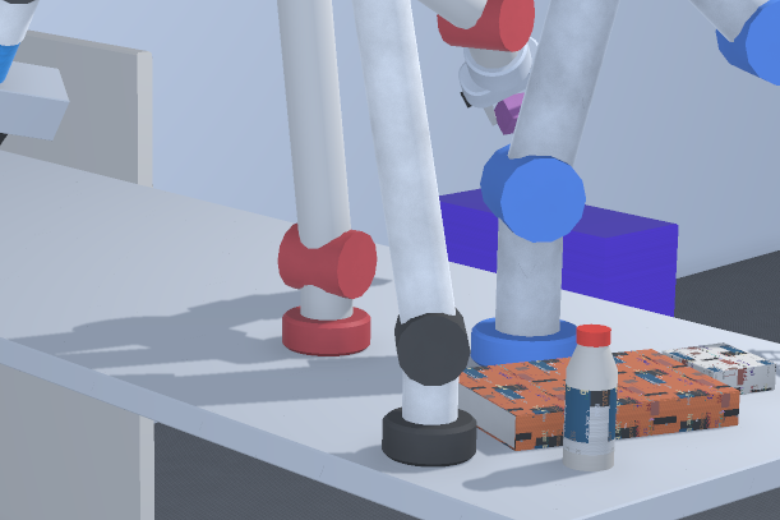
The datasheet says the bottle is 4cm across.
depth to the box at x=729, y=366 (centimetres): 215
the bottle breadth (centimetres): 4
